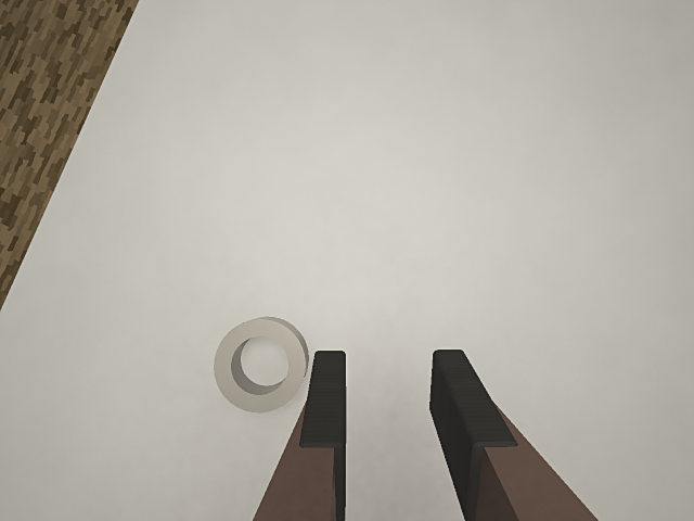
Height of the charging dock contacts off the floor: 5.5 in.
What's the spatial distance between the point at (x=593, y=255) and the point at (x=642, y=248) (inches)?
roughly 1.3 in
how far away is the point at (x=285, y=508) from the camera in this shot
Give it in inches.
2 in, roughly.
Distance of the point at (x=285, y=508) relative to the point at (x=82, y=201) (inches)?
approx 9.6 in
